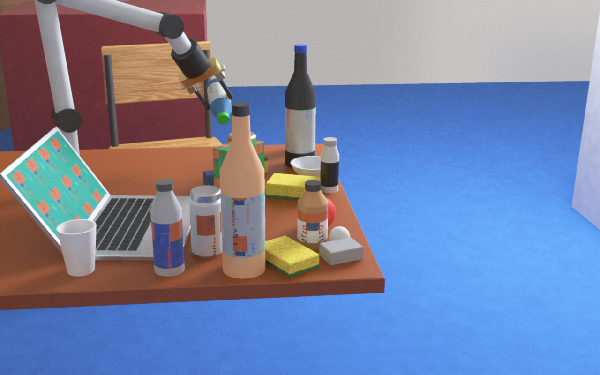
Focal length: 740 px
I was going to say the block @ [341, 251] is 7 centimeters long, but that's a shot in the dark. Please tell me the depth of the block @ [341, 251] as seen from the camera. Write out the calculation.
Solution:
Physical span ≈ 8.0 cm
Edges: (320, 255), (362, 247)
Span in the image = √((362 − 320)² + (255 − 247)²) = 43 px
Depth = focal length × physical span / span in the image = 740 × 8.0 / 43 = 137.7 cm
